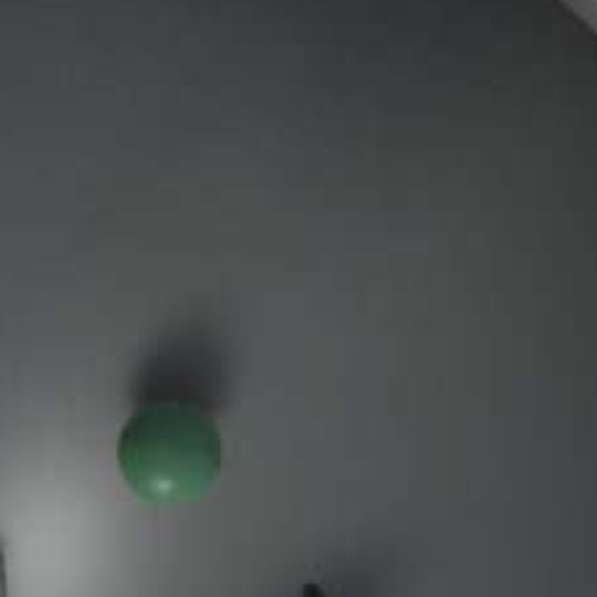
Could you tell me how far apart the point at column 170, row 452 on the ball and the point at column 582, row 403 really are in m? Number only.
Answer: 0.245
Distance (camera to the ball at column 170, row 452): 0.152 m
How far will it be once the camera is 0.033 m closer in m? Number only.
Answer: 0.119
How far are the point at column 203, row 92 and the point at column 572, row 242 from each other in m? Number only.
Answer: 0.19
